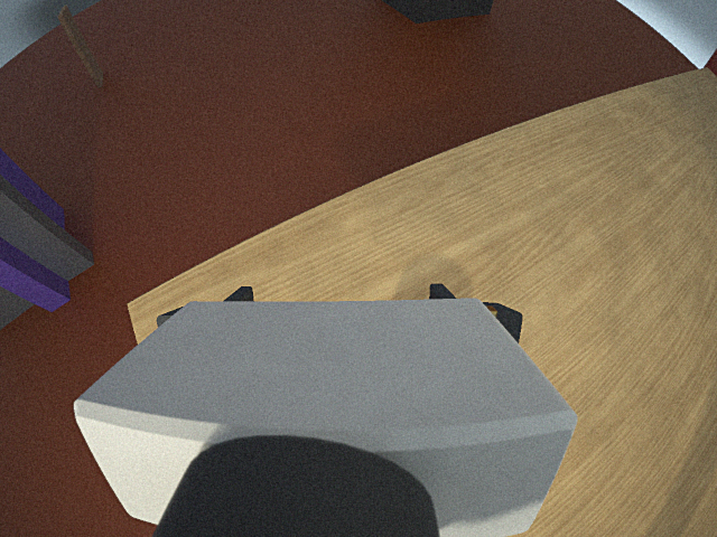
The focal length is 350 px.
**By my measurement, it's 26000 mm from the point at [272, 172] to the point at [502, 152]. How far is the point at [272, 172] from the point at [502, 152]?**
It looks closer to 999 mm, so I'd double-check that 26000 mm.

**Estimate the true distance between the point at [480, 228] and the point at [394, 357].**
325 mm

